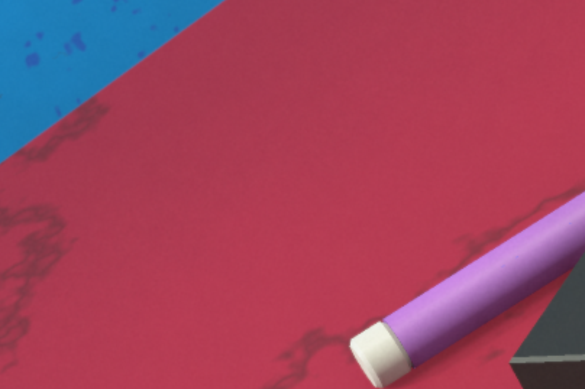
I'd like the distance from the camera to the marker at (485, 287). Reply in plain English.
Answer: Roughly 95 cm.
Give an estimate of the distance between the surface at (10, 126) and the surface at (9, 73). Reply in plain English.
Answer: About 1.6 cm.
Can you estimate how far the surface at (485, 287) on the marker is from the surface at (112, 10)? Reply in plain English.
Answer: 36 cm or so.
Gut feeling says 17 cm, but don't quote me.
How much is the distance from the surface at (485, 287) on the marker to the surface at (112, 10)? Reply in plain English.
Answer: Approximately 36 cm.
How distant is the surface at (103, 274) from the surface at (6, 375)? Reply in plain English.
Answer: About 3.6 cm, straight-line.
